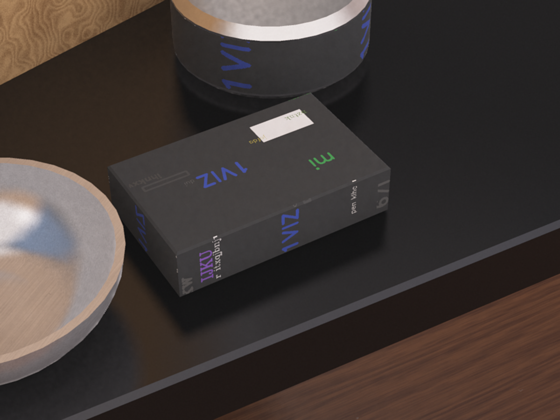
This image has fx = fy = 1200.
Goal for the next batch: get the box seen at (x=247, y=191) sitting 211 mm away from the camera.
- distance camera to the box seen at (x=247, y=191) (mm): 421
